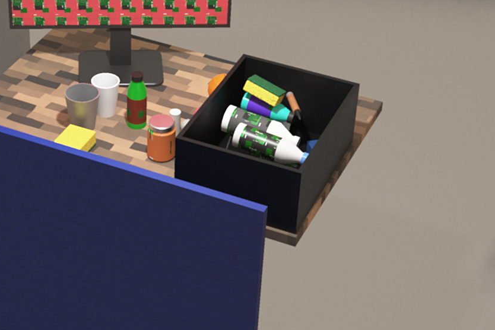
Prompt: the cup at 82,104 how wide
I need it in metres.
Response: 0.08 m

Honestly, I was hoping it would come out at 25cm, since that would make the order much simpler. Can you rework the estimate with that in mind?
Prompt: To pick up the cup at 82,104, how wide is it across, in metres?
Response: 0.08 m

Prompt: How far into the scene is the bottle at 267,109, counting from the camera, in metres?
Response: 3.17 m

